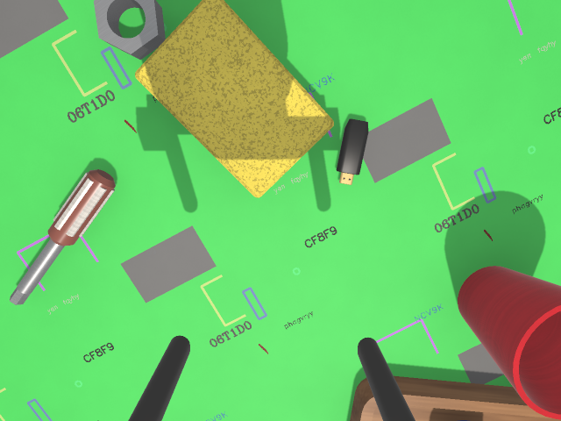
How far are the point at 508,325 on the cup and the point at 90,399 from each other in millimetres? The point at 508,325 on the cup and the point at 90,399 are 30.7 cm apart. 307 millimeters
